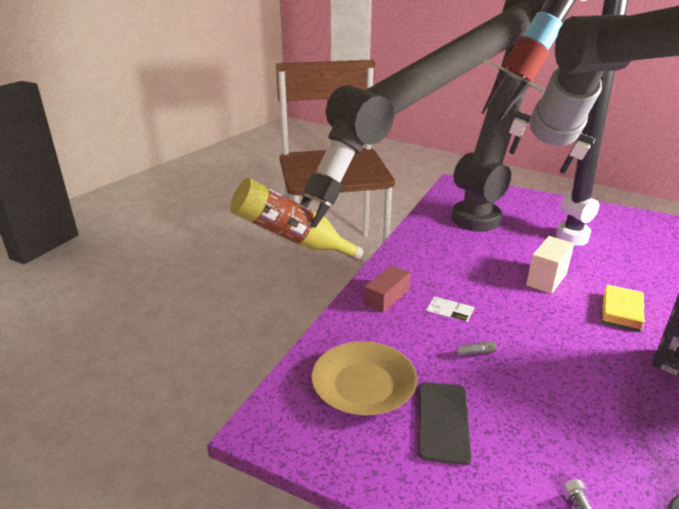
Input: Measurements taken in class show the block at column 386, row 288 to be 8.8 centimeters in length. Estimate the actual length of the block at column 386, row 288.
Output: 8.8 centimeters
